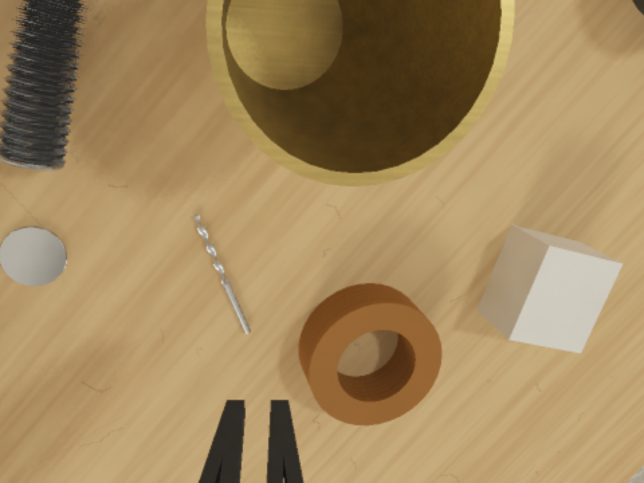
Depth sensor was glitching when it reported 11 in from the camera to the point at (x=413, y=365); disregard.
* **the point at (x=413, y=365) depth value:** 9.5 in
